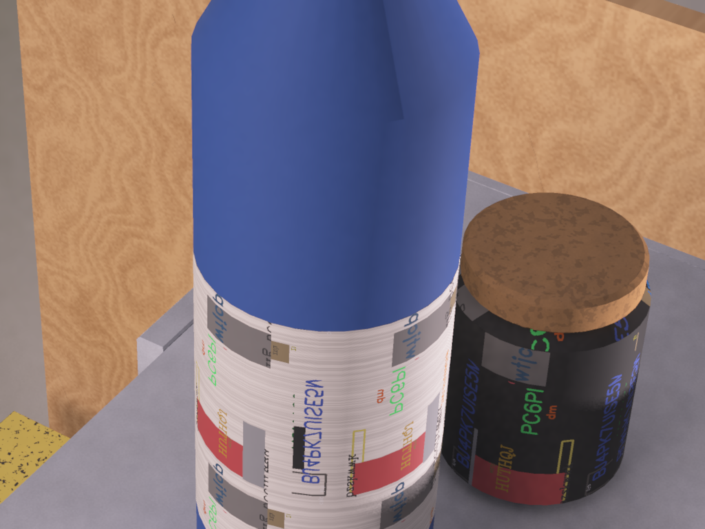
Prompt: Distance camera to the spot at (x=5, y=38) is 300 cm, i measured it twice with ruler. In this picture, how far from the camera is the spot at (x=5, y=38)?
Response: 300 cm

